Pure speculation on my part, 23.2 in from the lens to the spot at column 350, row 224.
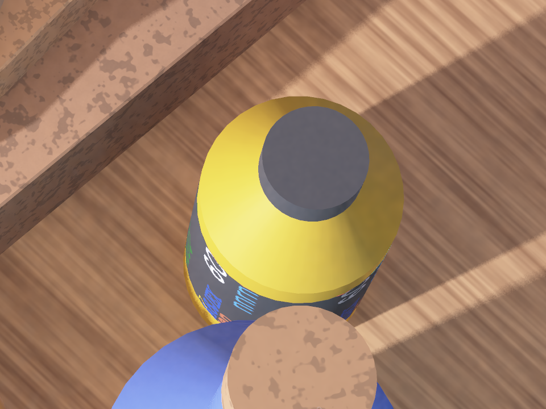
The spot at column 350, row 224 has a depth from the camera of 28.3 in.
